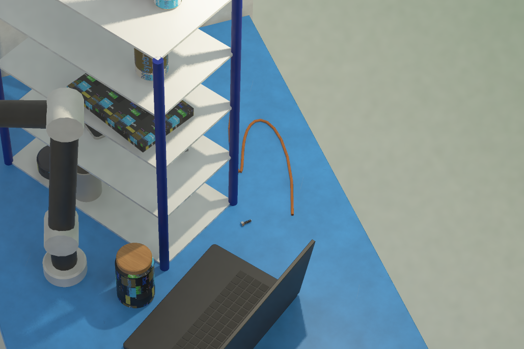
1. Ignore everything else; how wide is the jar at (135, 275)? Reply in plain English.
Just about 0.08 m.
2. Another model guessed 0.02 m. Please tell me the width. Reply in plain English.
0.08 m
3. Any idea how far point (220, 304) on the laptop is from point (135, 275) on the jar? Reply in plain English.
Approximately 0.2 m.
